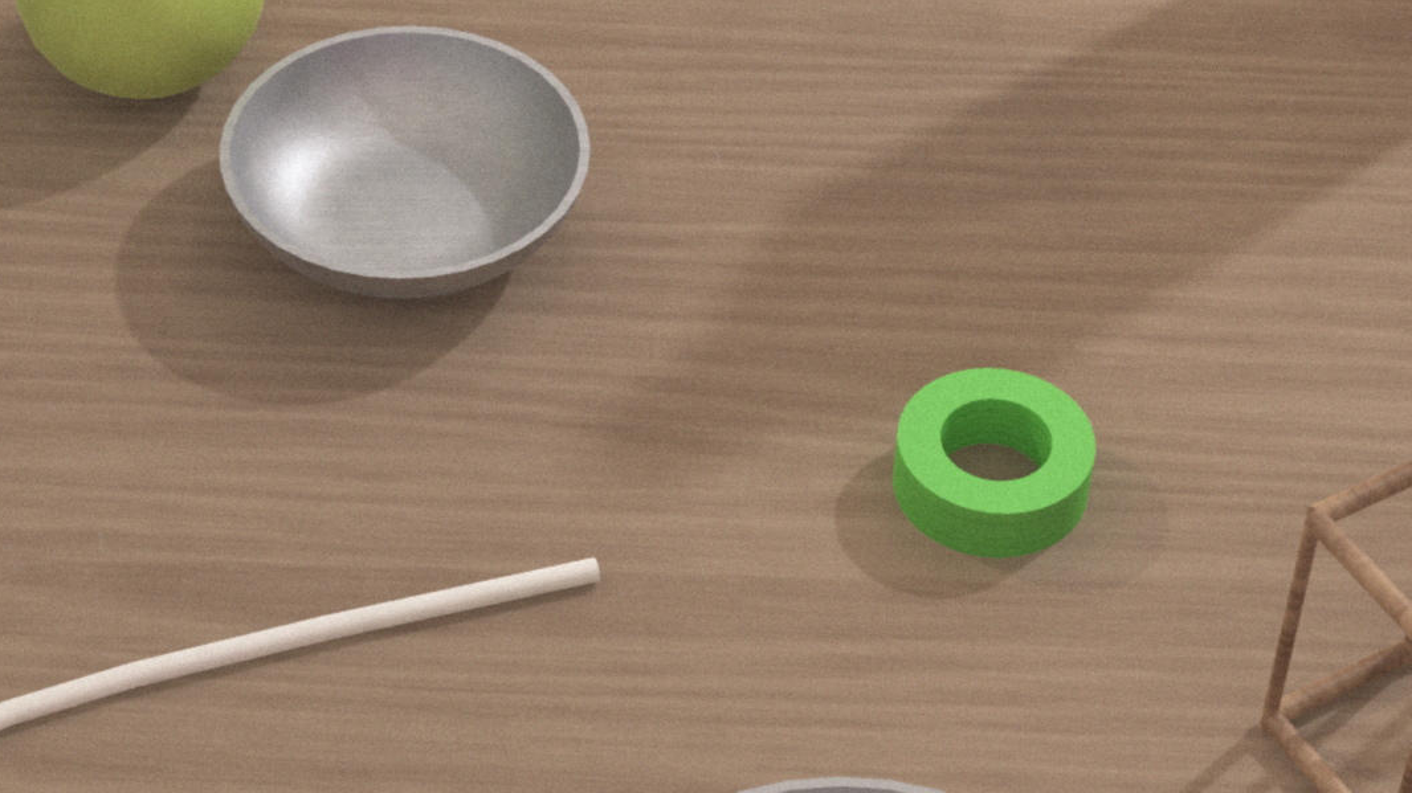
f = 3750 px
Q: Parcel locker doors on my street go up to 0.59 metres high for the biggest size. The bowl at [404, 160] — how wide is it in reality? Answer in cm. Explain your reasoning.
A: Distance from the camera ~ 113.4 cm
Edge pixels: (220, 162), (587, 162)
Apparent size = 587 - 220 = 367 px
Real size = distance from the camera * apparent size / focal length = 113.4 * 367 / 3750 = 11.1 cm
